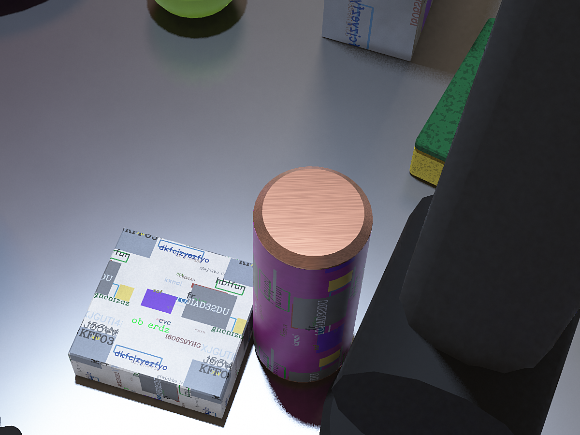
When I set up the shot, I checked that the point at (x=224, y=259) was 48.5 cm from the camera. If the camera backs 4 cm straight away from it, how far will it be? 52.5 cm
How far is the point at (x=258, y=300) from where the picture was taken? 43.7 cm
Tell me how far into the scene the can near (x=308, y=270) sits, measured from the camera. 39.1 cm
